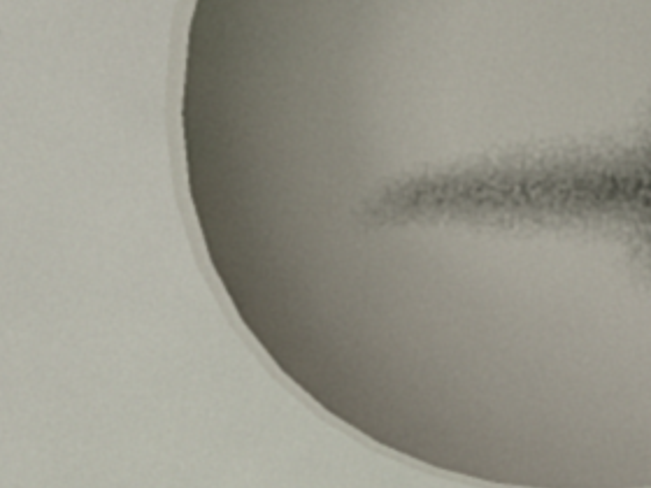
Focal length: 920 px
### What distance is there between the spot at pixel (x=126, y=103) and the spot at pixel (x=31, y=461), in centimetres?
11.8cm

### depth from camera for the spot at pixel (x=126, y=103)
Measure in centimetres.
20.5cm

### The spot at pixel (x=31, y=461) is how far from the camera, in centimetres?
26.5cm

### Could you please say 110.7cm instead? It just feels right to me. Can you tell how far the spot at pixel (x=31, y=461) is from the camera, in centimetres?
26.5cm

